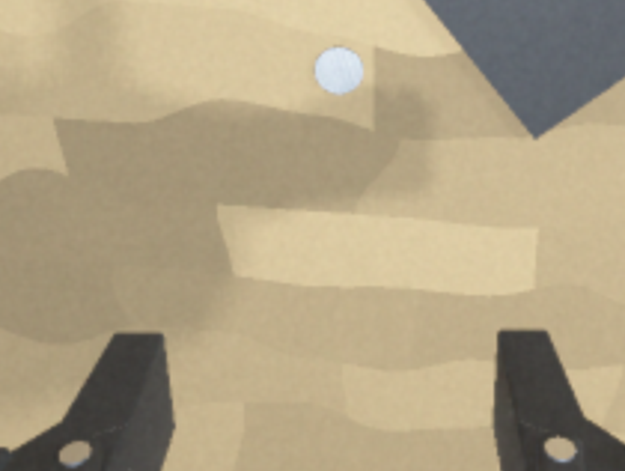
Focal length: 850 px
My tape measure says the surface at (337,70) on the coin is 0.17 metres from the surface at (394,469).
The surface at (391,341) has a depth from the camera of 0.322 metres.
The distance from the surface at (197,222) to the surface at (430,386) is 0.109 metres.
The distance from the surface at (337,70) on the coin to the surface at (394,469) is 0.17 metres.
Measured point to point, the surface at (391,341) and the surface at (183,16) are 0.14 metres apart.
